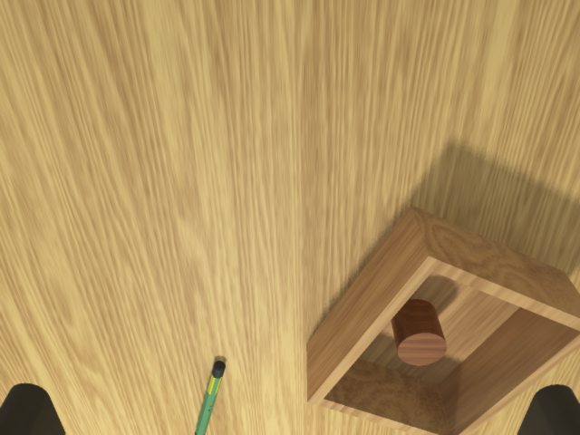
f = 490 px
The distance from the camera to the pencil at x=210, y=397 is 33.3 cm.
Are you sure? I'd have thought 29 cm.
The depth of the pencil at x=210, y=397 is 33.3 cm.
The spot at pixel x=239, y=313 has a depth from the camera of 29.6 cm.
